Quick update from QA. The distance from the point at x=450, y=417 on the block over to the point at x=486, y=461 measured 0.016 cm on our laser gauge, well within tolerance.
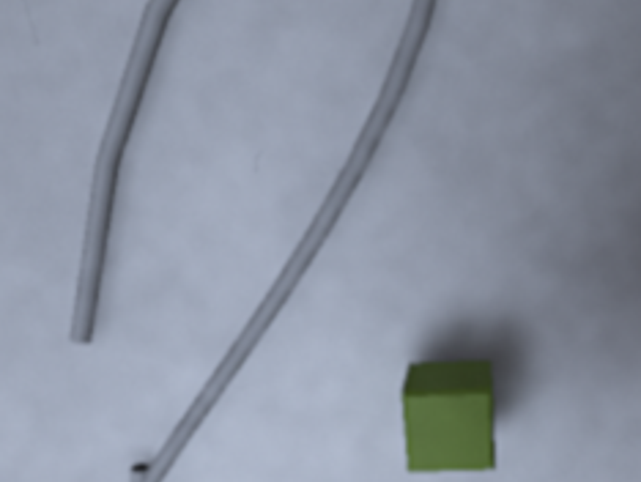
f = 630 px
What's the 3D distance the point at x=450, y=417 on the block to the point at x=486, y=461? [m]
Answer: Roughly 0.016 meters. The 0.016 cm figure must have the wrong number or unit.
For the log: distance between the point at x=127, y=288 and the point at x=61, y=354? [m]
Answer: 0.03 meters
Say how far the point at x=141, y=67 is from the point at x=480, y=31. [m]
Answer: 0.085 meters
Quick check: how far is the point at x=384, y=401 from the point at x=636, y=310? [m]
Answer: 0.078 meters
